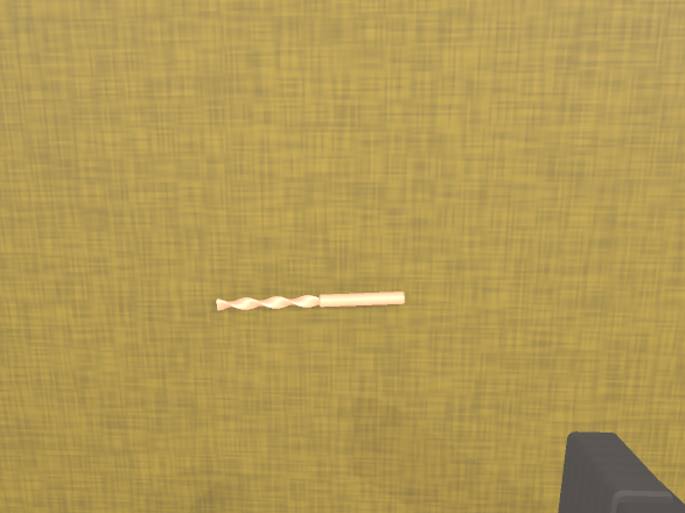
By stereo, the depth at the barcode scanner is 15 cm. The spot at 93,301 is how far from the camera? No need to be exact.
Along the camera's viewing axis, the spot at 93,301 is 21 cm out.
